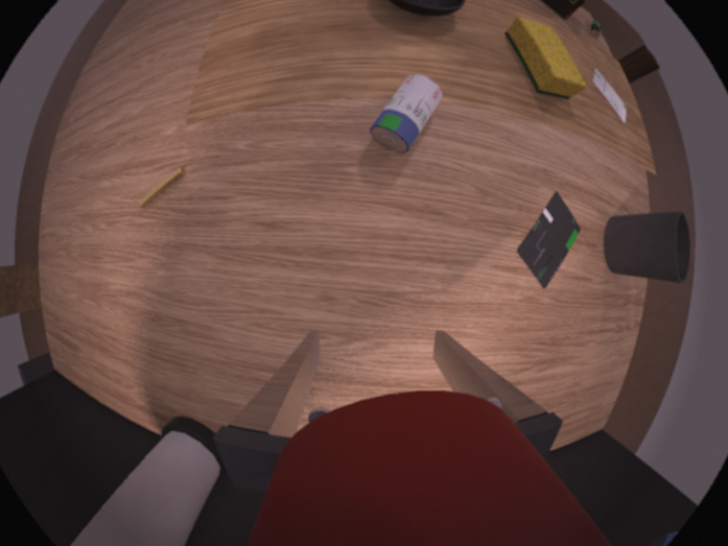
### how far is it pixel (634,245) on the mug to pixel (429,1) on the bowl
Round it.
35 centimetres.

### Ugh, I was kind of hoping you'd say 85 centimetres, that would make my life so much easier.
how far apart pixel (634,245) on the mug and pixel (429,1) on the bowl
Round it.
35 centimetres.

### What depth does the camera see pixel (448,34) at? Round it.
18 centimetres.

